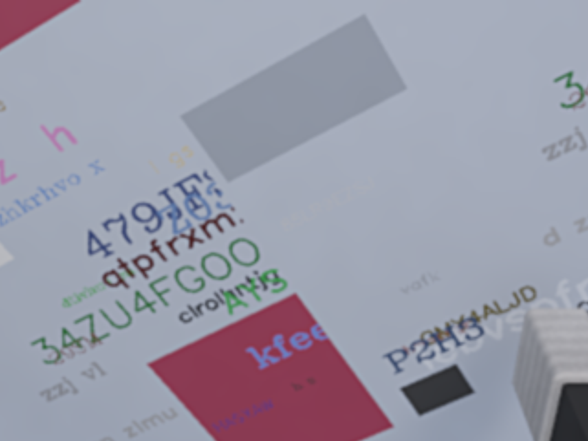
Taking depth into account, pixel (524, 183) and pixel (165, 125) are 57 mm apart.
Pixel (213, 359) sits 153 mm from the camera.
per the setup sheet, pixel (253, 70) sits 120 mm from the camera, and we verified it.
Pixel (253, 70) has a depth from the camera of 120 mm.
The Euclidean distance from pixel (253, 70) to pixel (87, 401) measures 72 mm.
